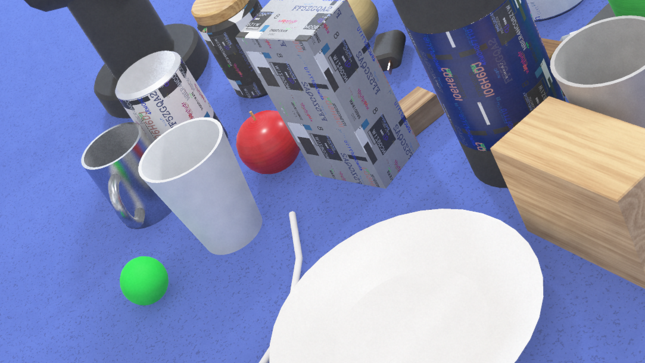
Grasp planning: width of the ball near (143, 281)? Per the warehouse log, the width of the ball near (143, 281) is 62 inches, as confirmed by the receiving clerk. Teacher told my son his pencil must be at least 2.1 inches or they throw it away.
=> It looks closer to 1.6 inches, so I'd double-check that 62 inches.
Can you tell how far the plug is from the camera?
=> It's 40.6 inches away.
